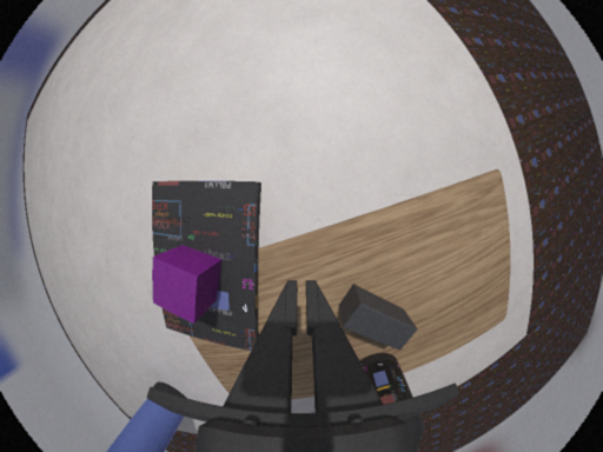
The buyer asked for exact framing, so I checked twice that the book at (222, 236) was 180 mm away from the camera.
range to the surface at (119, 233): 203 mm
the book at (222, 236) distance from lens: 180 mm
